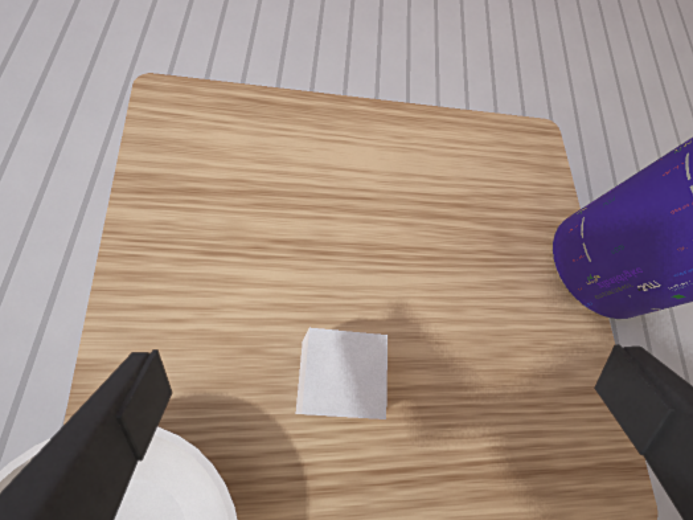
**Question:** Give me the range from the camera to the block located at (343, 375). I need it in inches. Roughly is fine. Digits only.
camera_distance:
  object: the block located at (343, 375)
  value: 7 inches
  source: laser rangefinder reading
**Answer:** 7

